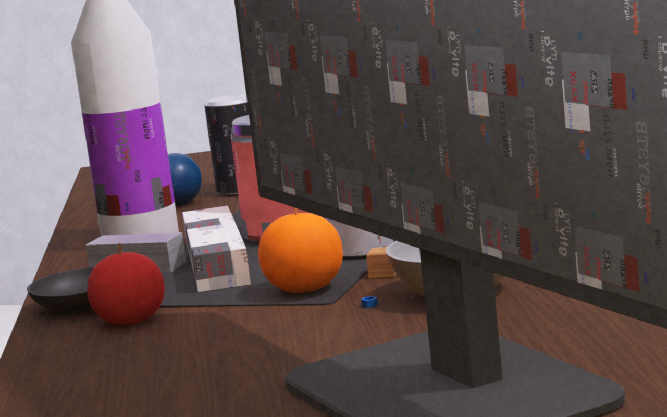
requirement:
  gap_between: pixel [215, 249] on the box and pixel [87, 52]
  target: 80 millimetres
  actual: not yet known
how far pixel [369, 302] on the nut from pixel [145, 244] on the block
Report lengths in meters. 0.301 meters.
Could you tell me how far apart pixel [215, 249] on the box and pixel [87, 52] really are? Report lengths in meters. 0.308 meters.
